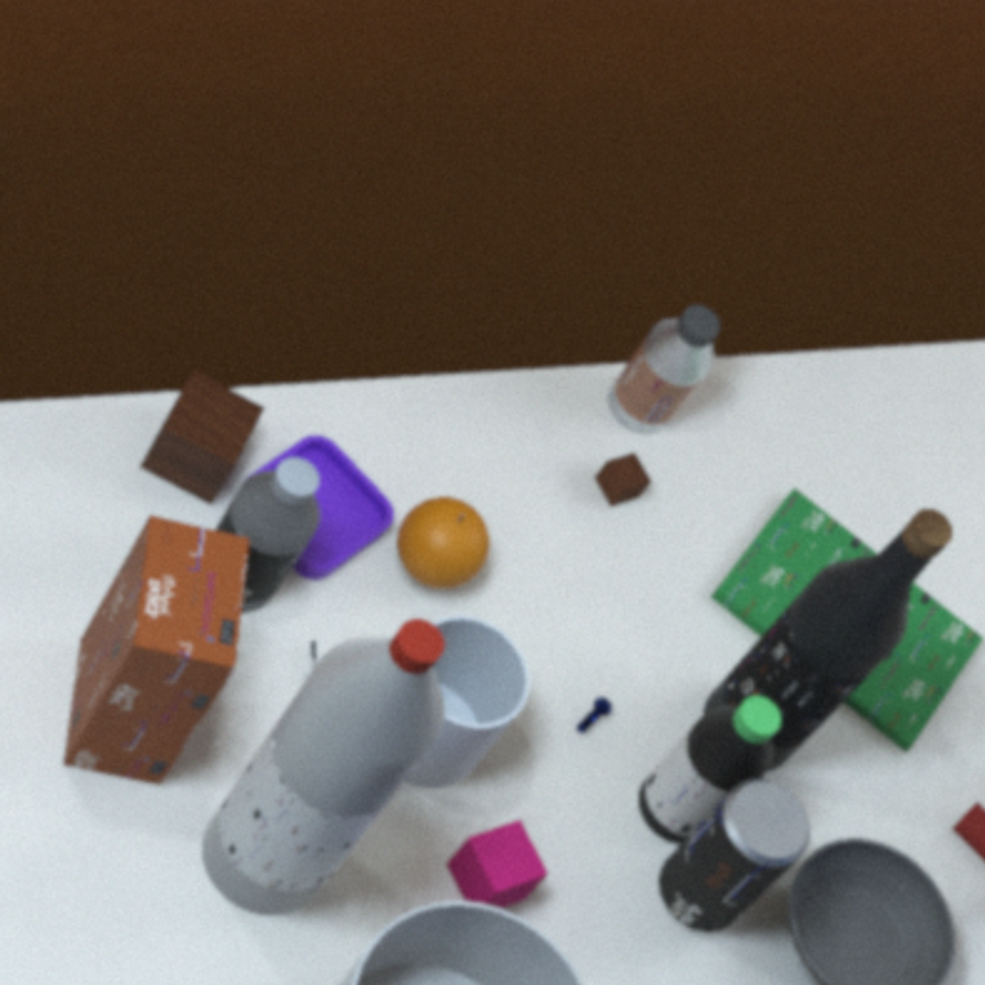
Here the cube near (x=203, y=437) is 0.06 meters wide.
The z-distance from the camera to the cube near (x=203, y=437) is 2.52 meters.
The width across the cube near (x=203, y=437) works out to 0.06 meters.
